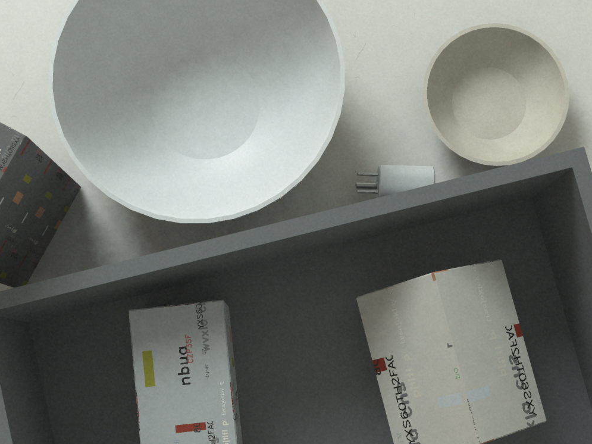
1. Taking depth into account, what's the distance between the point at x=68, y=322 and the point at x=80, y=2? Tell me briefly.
It comes to 228 mm.
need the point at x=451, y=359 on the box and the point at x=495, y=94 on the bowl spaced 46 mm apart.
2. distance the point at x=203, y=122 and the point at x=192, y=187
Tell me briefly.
53 mm or so.
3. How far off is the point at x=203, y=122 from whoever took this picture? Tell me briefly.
It's roughly 817 mm from the lens.
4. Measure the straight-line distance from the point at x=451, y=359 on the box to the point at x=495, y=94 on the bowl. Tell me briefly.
Around 226 mm, point to point.
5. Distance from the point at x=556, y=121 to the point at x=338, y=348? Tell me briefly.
My estimate is 226 mm.
